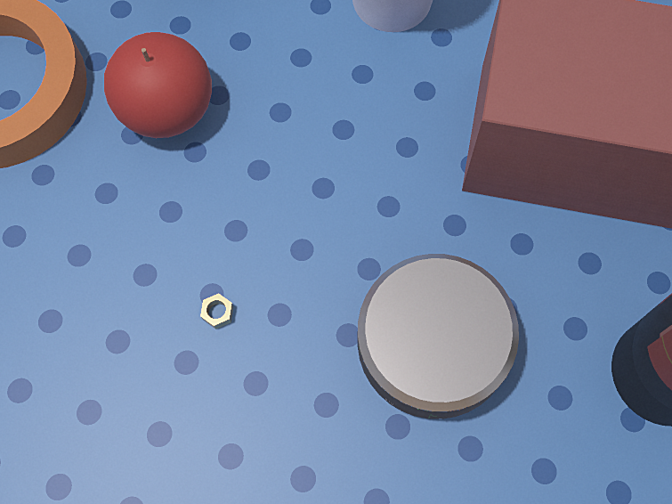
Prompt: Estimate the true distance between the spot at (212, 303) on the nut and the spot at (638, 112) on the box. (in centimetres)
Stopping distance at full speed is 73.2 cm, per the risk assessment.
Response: 25 cm

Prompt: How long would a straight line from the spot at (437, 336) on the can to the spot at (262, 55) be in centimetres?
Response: 21.7 cm

